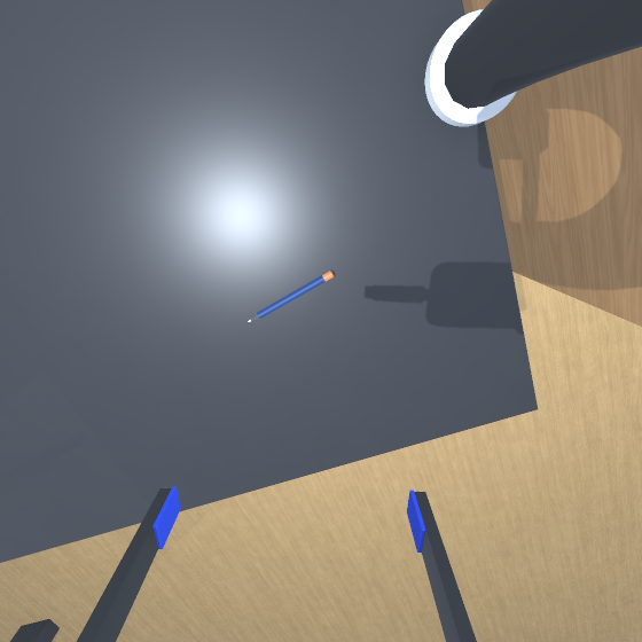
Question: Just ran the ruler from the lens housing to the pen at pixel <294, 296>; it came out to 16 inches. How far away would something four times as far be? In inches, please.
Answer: 64 inches.

